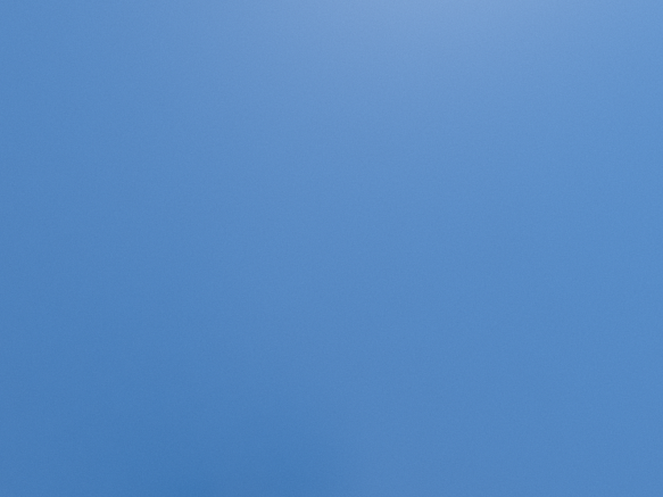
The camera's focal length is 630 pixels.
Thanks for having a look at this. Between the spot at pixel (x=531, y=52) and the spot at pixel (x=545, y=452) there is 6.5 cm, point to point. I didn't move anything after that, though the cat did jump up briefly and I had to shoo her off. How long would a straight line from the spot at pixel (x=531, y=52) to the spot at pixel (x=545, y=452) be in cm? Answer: 6.5cm
